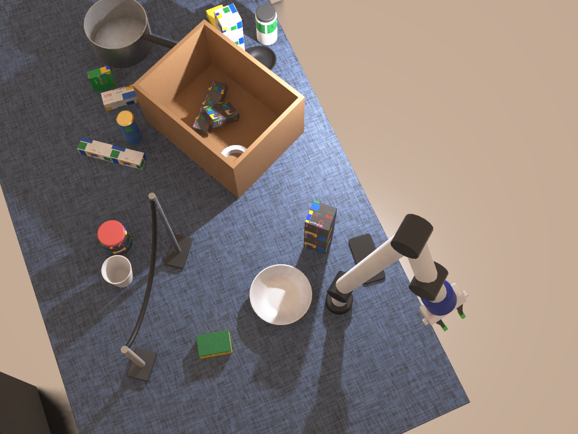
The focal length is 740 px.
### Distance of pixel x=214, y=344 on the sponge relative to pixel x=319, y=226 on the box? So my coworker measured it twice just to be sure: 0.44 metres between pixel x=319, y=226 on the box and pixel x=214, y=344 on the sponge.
0.44 metres

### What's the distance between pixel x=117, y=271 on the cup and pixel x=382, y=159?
1.52 metres

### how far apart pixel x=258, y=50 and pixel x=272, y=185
0.47 metres

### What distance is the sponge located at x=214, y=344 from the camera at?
2.04 metres

